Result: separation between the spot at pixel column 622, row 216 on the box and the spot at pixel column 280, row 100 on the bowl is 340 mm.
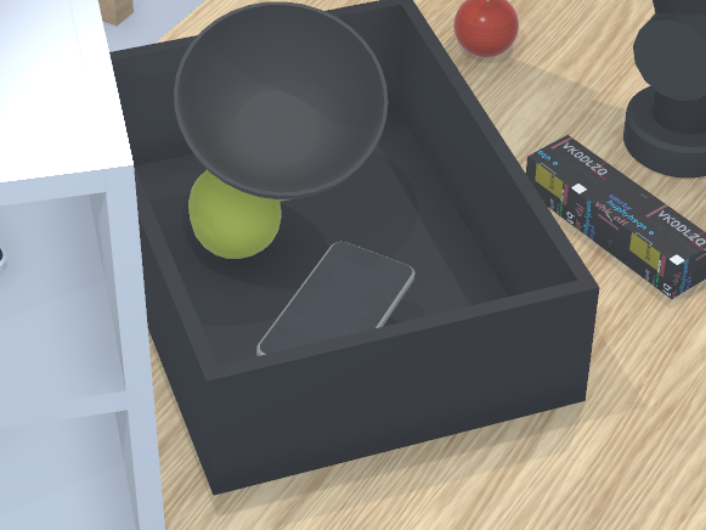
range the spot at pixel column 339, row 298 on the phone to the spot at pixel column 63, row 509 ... 426 mm
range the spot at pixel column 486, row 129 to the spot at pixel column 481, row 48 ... 299 mm
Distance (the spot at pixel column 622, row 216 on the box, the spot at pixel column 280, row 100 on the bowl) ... 340 mm
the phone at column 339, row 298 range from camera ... 1723 mm
